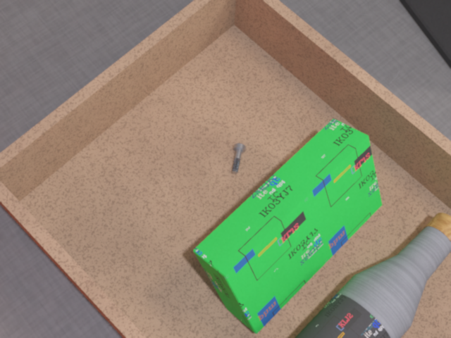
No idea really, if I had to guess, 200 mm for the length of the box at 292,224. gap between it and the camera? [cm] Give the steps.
Real size ~ 17.2 cm
Edges: (219, 297), (370, 146)
Size in the image = sqrt((370 - 219)**2 + (297 - 146)**2) = 214 px
Focal length ~ 670 px
Distance from the camera = focal length * real size / size in the image = 670 * 17.2 / 214 = 53.9 cm
